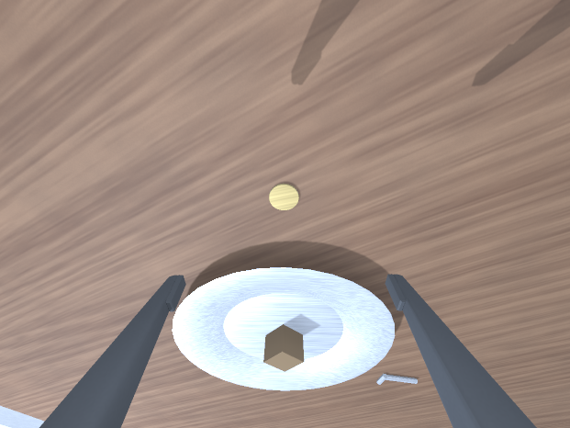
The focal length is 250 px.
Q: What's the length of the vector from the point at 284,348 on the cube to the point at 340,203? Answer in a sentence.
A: Measured in 3D, the distance from the point at 284,348 on the cube to the point at 340,203 is 6 in.
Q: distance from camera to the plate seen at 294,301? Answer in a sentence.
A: The plate seen at 294,301 sits 9.3 in from the camera.
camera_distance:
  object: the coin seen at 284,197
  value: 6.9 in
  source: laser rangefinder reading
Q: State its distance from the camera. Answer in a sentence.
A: The coin seen at 284,197 has a depth from the camera of 6.9 in.
